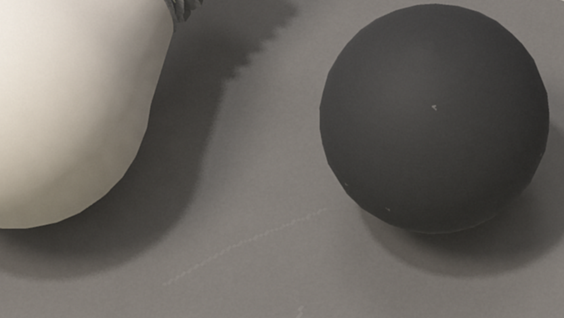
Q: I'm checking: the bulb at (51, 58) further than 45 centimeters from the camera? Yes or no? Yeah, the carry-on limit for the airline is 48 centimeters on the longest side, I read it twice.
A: No
